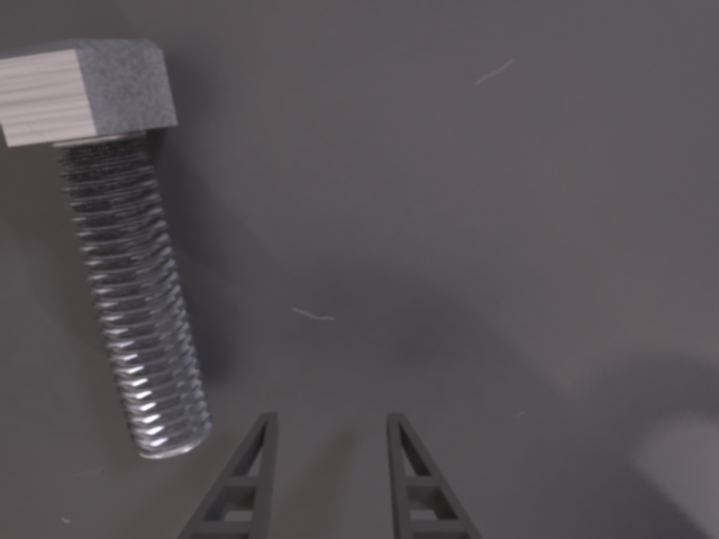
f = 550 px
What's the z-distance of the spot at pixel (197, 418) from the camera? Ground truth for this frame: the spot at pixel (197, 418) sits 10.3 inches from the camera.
10.3 inches.
